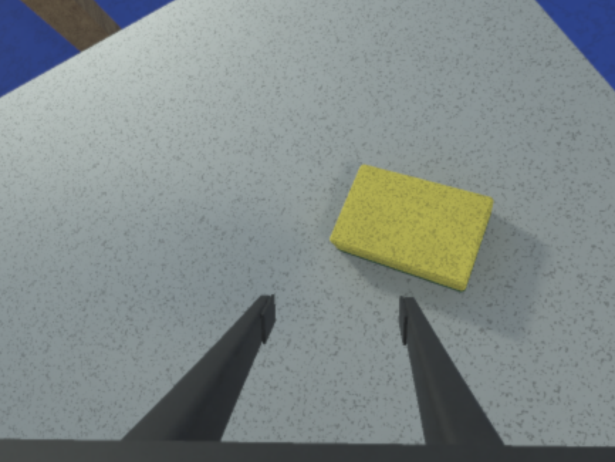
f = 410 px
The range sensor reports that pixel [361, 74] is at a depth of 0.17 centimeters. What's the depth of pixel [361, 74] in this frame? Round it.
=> It looks closer to 36 centimeters, so I'd double-check that 0.17 centimeters.
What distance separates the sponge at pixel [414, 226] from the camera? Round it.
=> 27 centimeters
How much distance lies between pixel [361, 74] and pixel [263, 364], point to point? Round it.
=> 25 centimeters
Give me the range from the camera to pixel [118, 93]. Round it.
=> 45 centimeters
